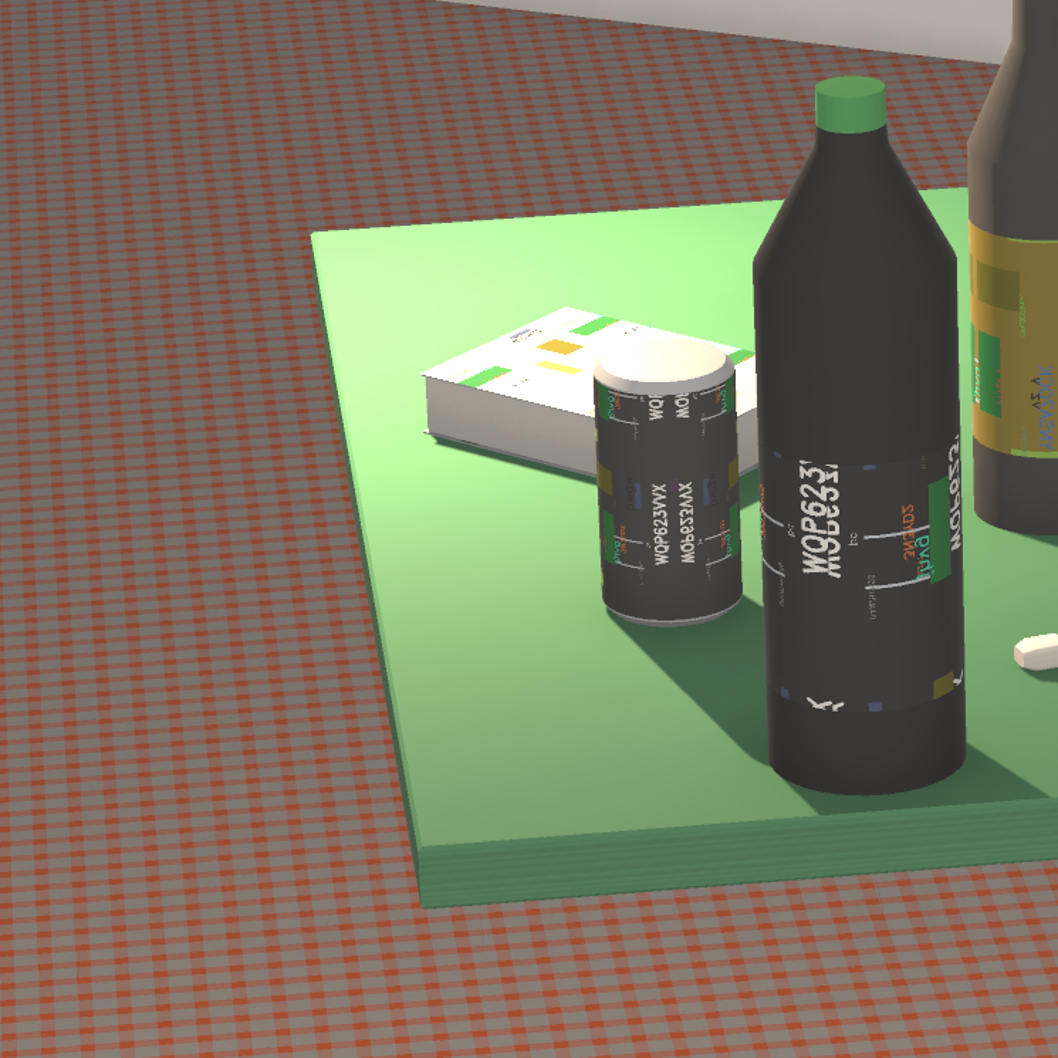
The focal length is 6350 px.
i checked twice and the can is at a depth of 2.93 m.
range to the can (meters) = 2.93
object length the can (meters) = 0.13
